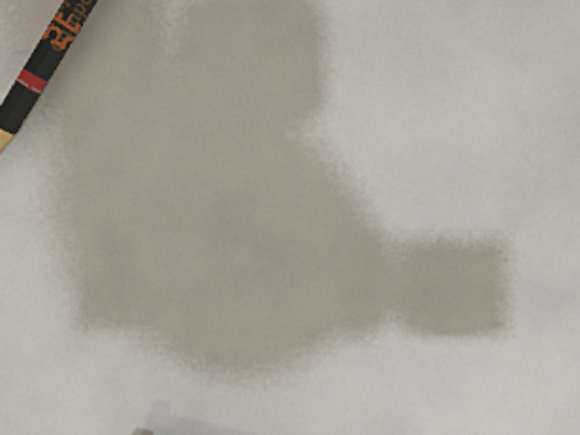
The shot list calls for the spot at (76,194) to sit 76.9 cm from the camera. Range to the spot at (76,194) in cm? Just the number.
21
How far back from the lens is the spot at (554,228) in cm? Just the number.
18.1
